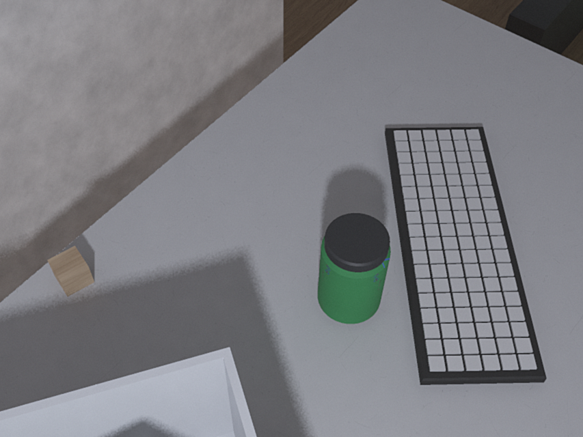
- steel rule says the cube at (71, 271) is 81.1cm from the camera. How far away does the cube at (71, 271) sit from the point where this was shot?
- 81.1cm
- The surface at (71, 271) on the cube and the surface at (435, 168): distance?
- 45.4cm
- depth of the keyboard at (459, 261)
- 84.5cm
